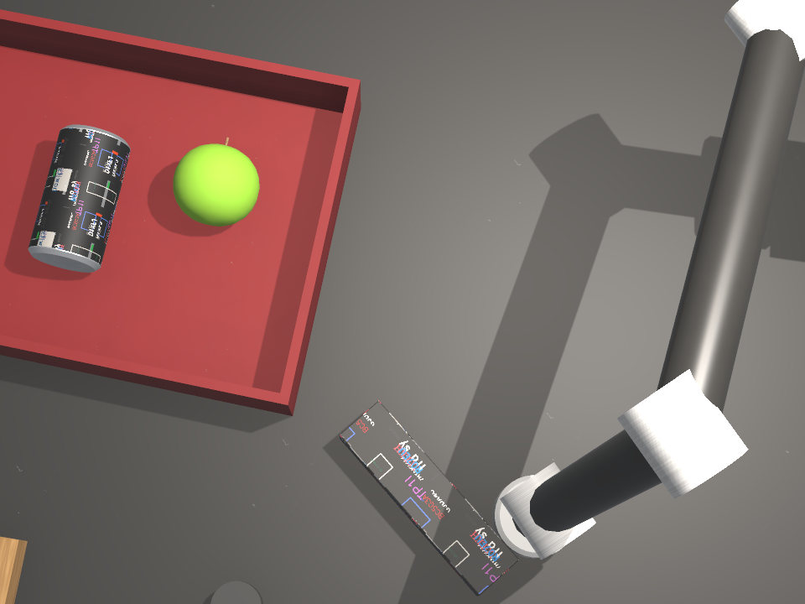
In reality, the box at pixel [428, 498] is 1.9 in wide.
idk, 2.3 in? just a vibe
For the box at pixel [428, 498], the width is 1.9 in.
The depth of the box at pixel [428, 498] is 46.2 in.
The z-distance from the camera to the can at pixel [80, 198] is 47.3 in.
